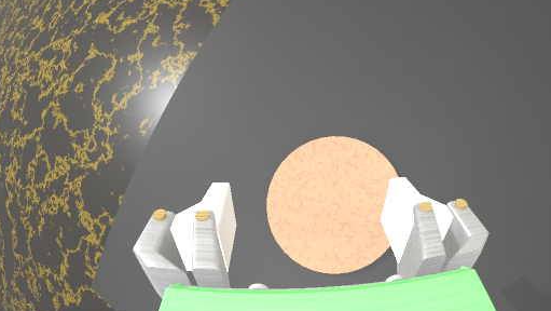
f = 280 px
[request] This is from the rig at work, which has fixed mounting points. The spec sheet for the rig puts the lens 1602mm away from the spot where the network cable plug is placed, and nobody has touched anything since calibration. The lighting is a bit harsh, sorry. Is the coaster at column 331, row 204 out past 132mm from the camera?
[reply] yes
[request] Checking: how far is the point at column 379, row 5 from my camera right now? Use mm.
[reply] The camera is separated from the point at column 379, row 5 by 215mm.
